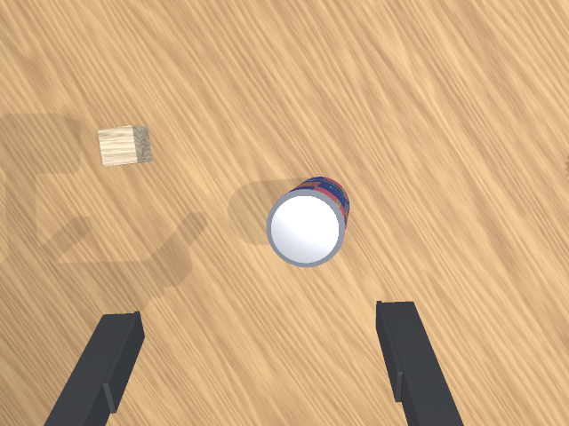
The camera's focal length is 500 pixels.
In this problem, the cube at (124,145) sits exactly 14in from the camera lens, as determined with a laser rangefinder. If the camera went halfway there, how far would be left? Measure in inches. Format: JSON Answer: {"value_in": 7}
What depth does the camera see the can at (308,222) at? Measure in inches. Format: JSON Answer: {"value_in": 10.3}
